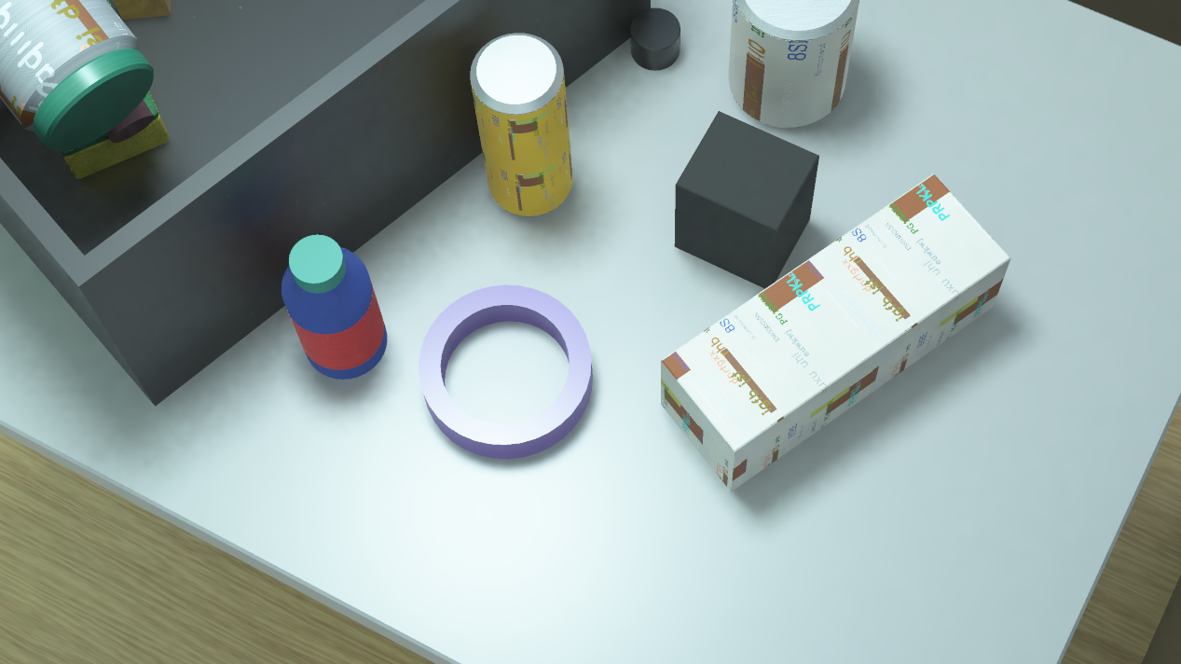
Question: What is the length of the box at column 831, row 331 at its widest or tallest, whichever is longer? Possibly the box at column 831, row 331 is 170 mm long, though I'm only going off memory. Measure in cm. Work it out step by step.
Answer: Depth ~ 113.9 cm
Edges: (684, 434), (980, 225)
Span in pixels = sqrt((980 - 684)**2 + (434 - 225)**2) = 362 px
Focal length ~ 1980 px
Actual span = depth * span in pixels / focal length = 113.9 * 362 / 1980 = 20.8 cm
